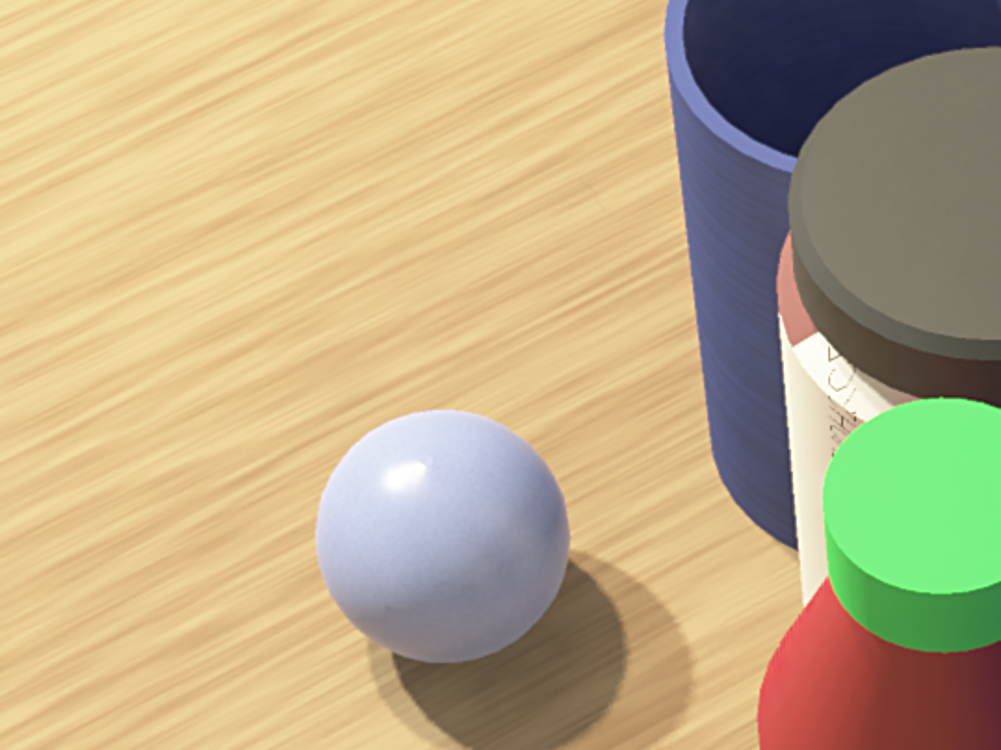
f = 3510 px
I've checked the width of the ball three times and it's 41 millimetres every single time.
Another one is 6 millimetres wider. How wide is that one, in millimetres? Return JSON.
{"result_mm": 47}
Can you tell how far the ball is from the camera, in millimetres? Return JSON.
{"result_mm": 563}
